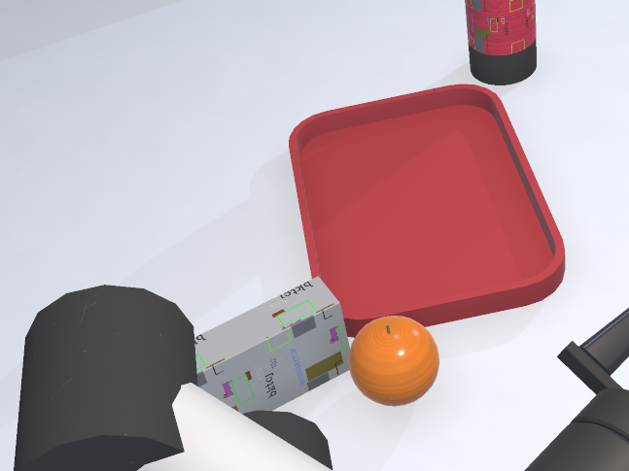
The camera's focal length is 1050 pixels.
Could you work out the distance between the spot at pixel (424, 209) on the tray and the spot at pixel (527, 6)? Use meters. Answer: 0.26 meters
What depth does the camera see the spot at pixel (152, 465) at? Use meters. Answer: 0.486 meters
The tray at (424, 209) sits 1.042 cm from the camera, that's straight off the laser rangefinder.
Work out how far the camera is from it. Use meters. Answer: About 1.042 meters, going by the photo. Is 1.042 cm a typo?
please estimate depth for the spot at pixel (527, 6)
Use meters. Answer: 1.118 meters
